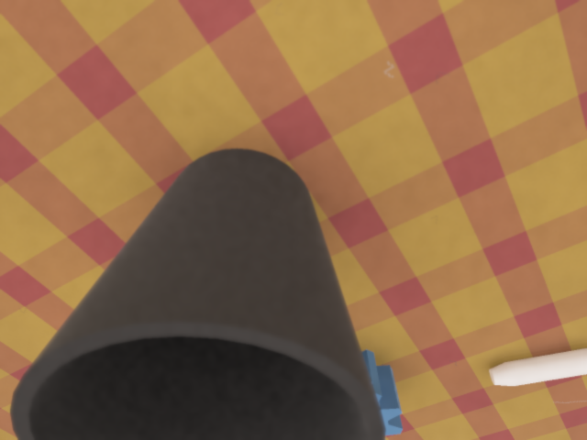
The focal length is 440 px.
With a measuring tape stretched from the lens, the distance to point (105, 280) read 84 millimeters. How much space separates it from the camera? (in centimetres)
8.4 centimetres
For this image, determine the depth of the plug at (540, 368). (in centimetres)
18.6 centimetres
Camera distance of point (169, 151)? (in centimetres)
13.6 centimetres
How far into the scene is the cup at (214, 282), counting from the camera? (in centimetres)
7.3 centimetres
